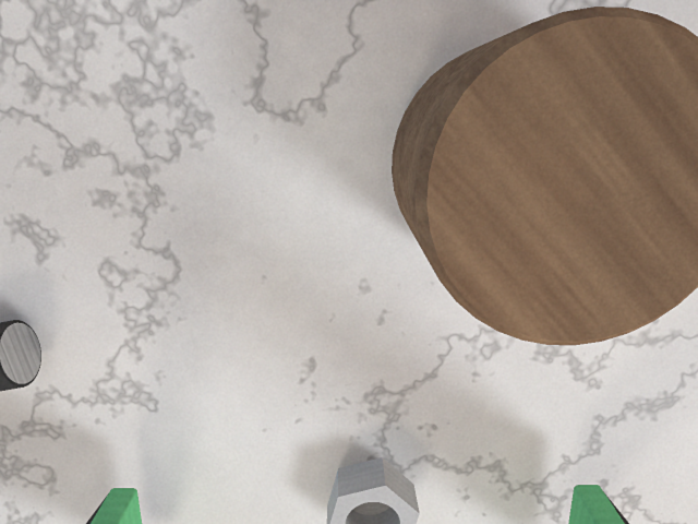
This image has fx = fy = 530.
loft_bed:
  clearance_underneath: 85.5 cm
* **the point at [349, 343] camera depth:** 12 cm.
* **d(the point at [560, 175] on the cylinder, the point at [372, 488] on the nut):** 8.2 cm.
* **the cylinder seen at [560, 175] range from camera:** 7.1 cm.
